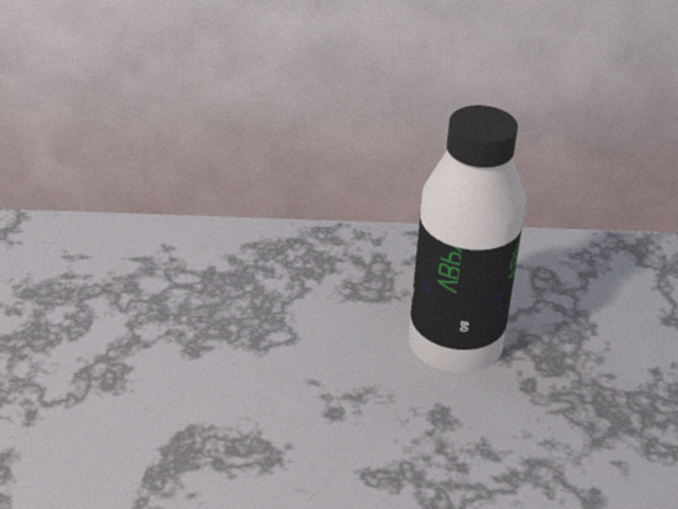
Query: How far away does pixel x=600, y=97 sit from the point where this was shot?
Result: 752 millimeters
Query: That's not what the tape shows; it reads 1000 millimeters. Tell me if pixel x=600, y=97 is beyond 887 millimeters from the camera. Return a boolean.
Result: true
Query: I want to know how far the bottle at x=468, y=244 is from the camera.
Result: 760 millimeters
